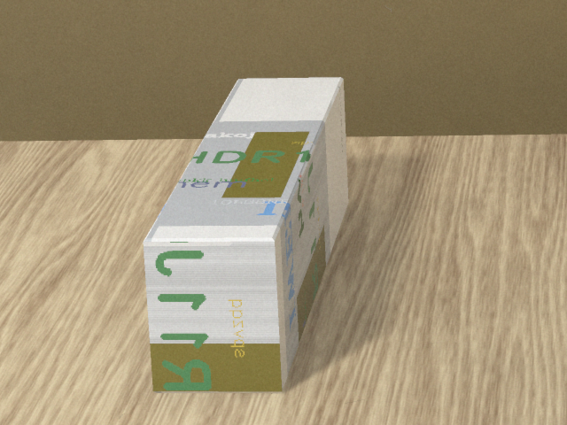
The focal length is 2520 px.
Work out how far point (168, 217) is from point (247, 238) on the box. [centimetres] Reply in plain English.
The 3D distance between point (247, 238) on the box and point (168, 217) comes to 3.3 cm.
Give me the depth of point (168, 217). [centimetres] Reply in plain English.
Along the camera's viewing axis, point (168, 217) is 73.1 cm out.
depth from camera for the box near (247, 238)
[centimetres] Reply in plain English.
In camera coordinates, the box near (247, 238) has a depth of 70.9 cm.
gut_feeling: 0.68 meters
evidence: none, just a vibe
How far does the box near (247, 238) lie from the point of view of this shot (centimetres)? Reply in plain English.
The camera sees the box near (247, 238) at a depth of 70.9 cm.
